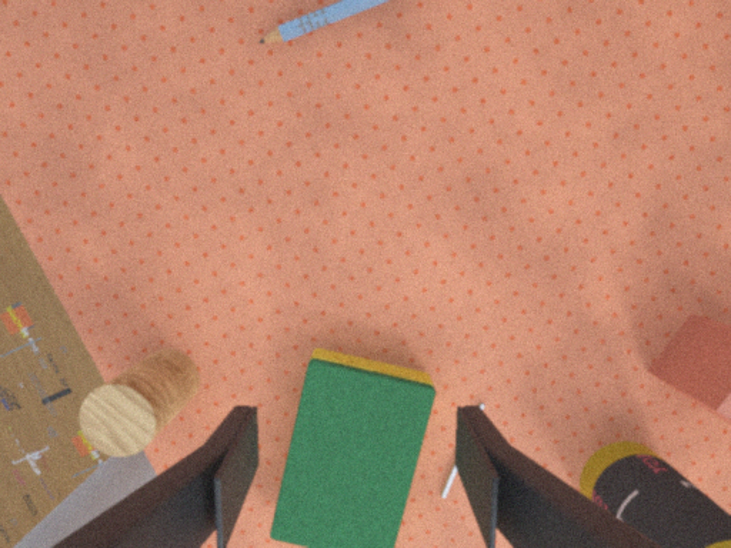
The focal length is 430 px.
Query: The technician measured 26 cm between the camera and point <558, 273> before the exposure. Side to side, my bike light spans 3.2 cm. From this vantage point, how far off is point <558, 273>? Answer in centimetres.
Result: 26 cm
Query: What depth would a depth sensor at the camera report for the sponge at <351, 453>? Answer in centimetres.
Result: 24.9 cm
